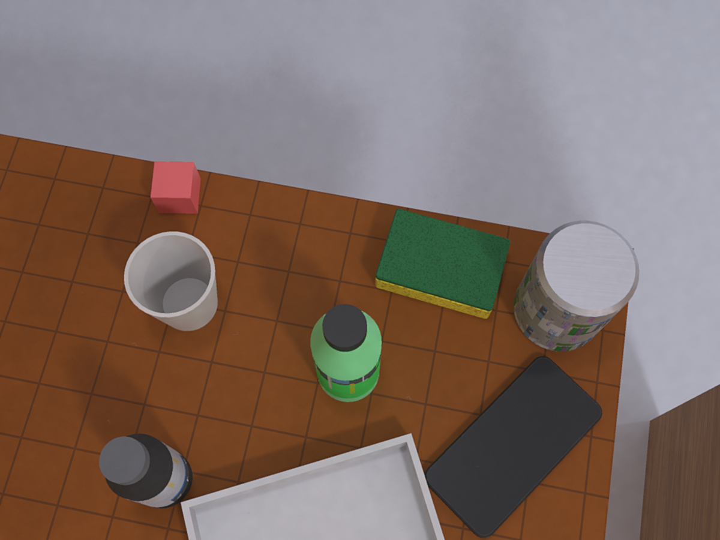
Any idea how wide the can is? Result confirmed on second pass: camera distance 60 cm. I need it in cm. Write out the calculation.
Distance = 60.0 cm (from the question)
Edges: (538, 251), (610, 320)
Size in the image = √((610 − 538)² + (320 − 251)²) = 100 px
Focal length ≈ 860 px
Real size = distance × size in the image / focal length = 60.0 × 100 / 860 = 7.0 cm
